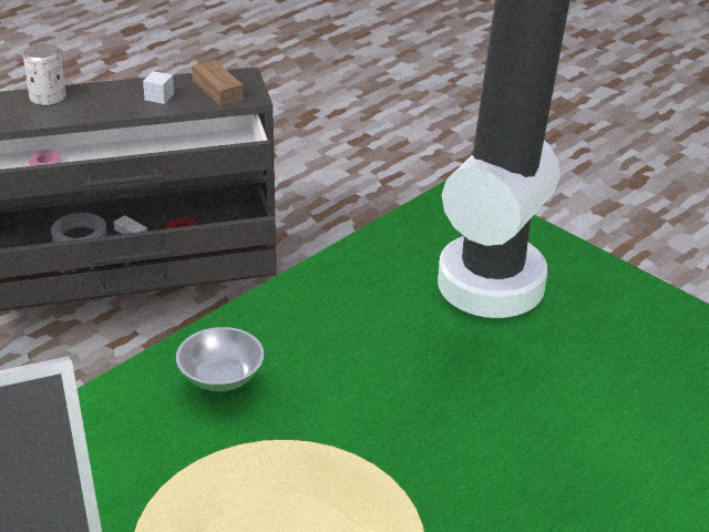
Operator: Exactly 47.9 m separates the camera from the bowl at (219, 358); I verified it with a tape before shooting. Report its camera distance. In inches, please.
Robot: Roughly 47.9 inches. The 47.9 m figure must have the wrong number or unit.
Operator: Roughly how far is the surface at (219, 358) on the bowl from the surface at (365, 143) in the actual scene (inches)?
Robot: ~86.4 inches.
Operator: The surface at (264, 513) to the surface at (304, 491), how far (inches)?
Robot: ~1.6 inches.
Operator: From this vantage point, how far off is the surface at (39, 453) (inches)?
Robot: ~36 inches.
